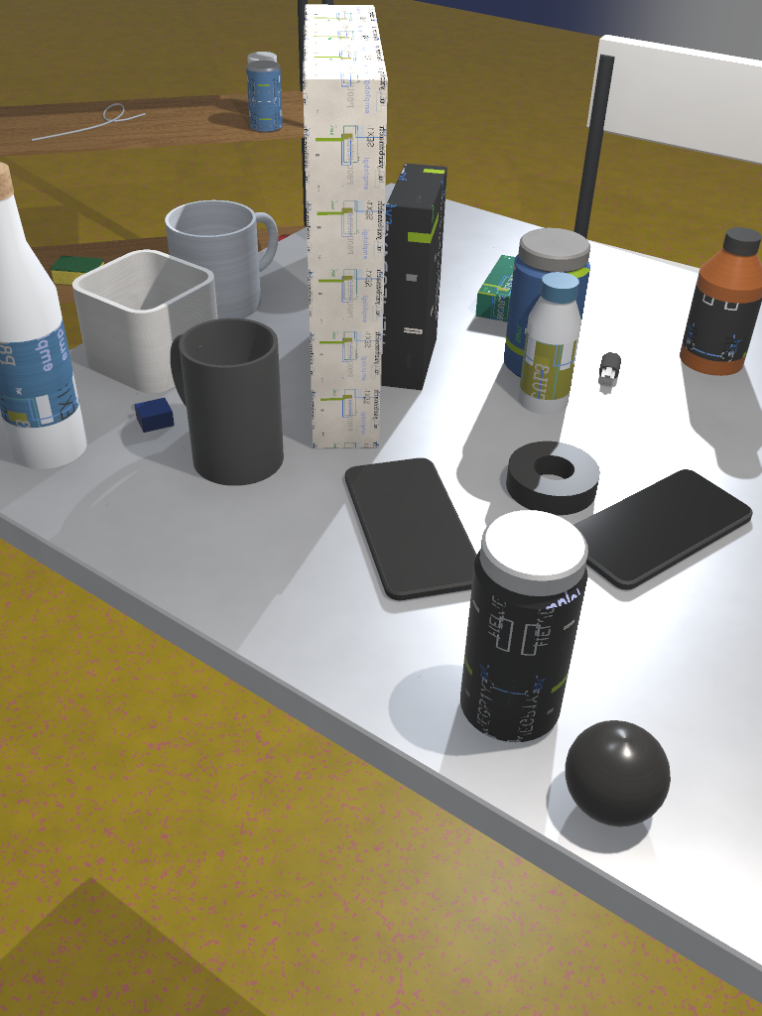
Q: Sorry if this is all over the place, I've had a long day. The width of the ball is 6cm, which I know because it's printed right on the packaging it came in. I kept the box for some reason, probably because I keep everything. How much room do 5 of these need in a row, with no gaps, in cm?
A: Going by the figure you gave, it's 30cm.
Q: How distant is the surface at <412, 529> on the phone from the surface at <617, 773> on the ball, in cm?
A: Straight line: 29cm.
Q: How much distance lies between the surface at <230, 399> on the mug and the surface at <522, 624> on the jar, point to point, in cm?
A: 34cm
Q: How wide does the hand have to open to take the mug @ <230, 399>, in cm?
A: 8cm
